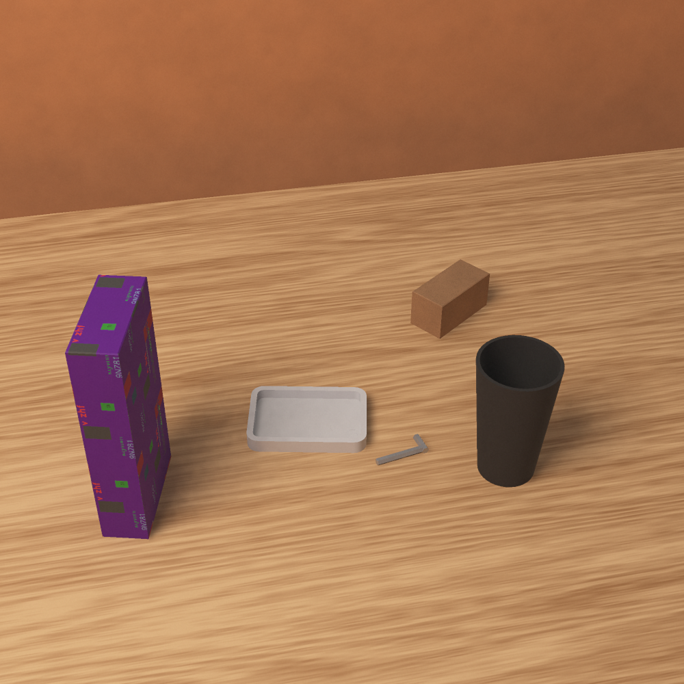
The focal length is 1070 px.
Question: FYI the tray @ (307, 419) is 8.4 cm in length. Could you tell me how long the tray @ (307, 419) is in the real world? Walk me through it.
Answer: Physical size ≈ 8.4 cm (as stated)
Answer: 8.4 cm
